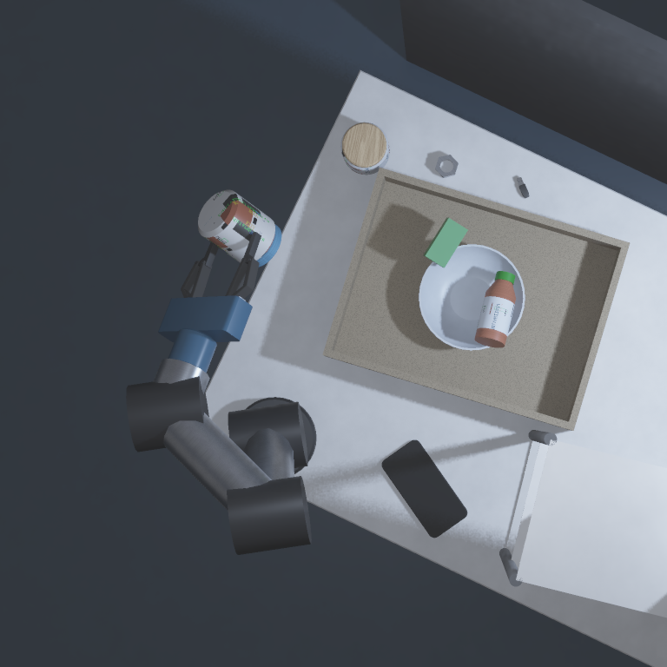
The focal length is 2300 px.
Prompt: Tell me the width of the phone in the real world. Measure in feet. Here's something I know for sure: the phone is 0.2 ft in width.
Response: 0.2 ft

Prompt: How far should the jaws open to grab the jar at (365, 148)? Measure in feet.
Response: 0.2 ft

